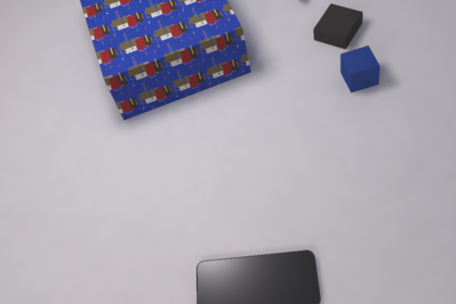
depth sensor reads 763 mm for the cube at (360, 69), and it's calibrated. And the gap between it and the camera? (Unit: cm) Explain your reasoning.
Distance = 76.3 cm (given)
So the depth is 76.3 cm.
